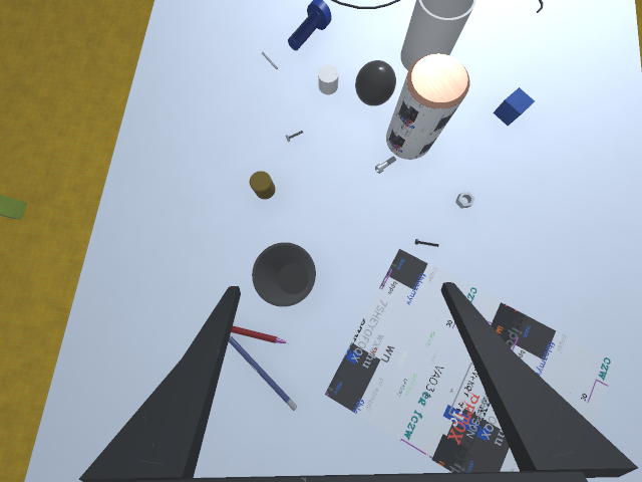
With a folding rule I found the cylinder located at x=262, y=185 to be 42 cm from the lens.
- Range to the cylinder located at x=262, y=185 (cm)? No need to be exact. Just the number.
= 42
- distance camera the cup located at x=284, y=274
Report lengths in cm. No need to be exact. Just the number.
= 43
